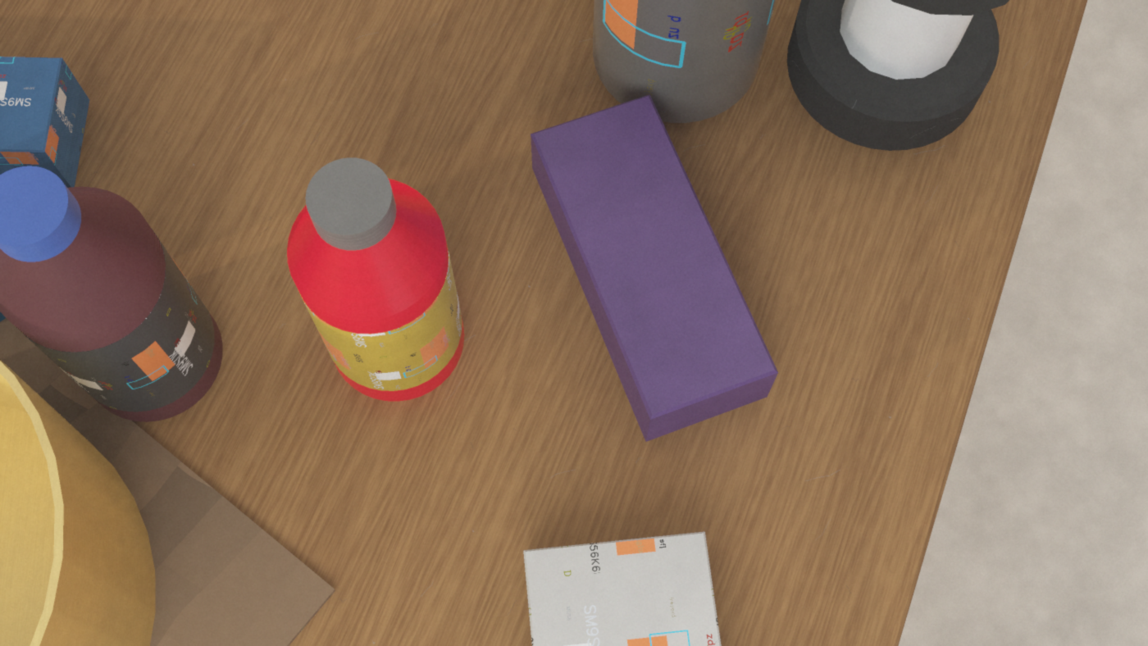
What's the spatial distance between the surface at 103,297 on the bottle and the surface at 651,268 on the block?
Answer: 22.2 cm
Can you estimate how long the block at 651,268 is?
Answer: 14.6 cm
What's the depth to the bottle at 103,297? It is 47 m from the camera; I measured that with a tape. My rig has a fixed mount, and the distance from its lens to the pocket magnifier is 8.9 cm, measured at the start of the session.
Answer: Roughly 46.9 cm. The 47 m figure must have the wrong number or unit.
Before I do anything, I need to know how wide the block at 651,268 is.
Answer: 6.1 cm
